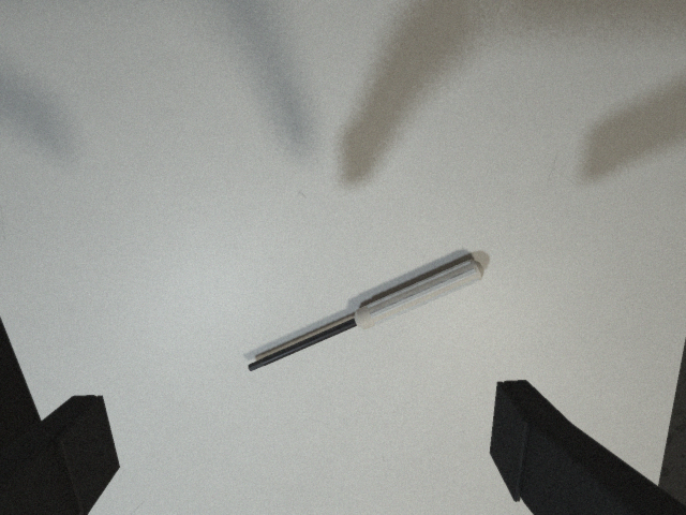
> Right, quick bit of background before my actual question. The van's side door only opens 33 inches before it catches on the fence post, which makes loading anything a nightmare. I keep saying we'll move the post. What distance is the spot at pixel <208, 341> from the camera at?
9 inches
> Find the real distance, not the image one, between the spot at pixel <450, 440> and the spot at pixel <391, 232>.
6 inches
